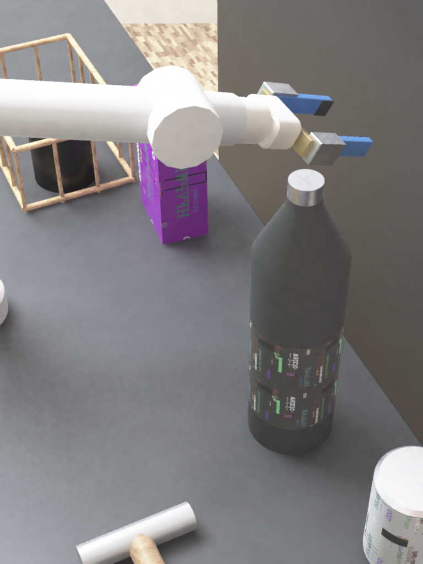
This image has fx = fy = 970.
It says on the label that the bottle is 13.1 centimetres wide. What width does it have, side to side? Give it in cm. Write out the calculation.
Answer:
Real size = 13.1 cm, as given
Answer: 13.1 cm
